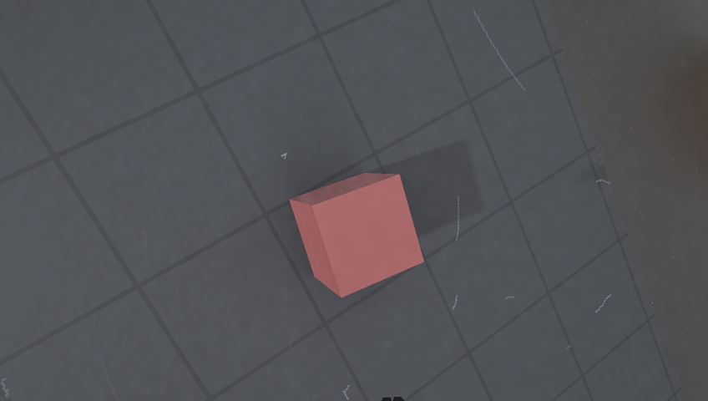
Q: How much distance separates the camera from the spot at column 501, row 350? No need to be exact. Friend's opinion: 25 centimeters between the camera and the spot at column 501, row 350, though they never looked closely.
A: 26 centimeters
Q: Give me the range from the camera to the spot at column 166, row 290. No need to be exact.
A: 20 centimeters
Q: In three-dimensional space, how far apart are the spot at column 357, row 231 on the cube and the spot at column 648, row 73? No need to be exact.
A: 130 centimeters
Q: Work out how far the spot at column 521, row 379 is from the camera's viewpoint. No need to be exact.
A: 27 centimeters
